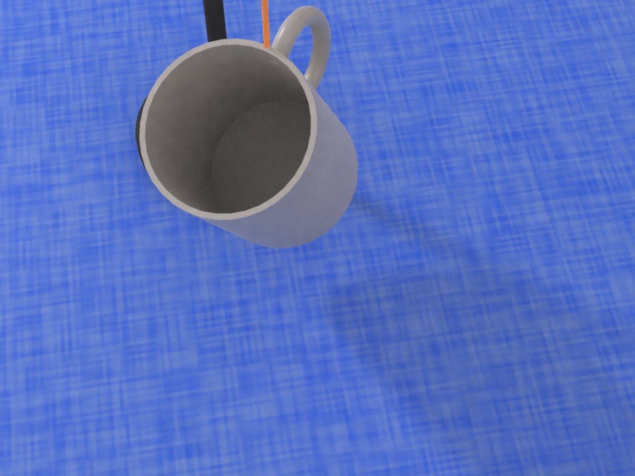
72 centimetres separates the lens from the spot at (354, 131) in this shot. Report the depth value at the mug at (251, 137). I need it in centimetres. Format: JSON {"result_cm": 62.8}
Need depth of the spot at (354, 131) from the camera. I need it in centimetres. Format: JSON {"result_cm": 72}
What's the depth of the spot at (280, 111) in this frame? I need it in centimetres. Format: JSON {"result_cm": 62.6}
